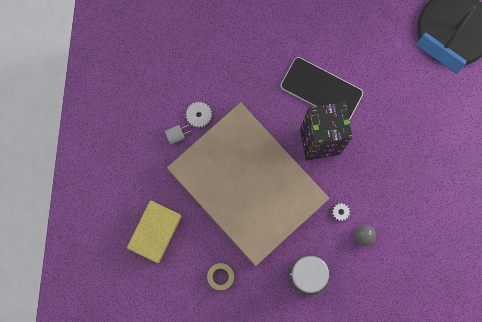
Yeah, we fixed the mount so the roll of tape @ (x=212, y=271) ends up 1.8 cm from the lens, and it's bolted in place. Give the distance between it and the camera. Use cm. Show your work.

1.8 cm can't be right, so I'll go by the picture.
Real span: about 5.1 cm
Edge pixels: (207, 276), (233, 276)
Span in pixels = 233 - 207 = 26 px
Focal length: about 900 px
Depth = focal length * real span / span in pixels = 900 * 5.1 / 26 = 176.5 cm
